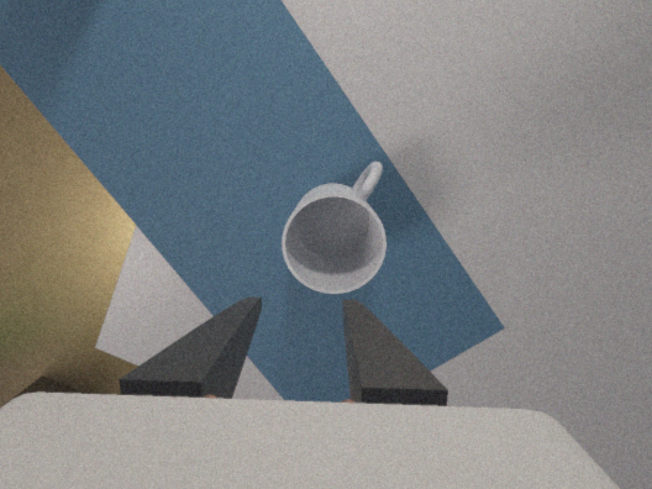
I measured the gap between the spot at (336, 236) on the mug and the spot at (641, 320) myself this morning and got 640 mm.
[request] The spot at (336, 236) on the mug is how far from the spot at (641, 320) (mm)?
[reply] 640 mm.
